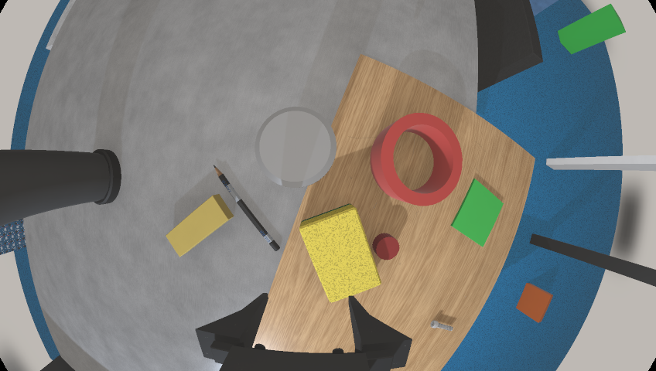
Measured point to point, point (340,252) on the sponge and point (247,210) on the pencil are 12 cm apart.
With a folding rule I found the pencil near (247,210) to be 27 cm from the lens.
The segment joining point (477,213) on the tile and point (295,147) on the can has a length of 29 cm.
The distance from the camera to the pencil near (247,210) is 27 cm.
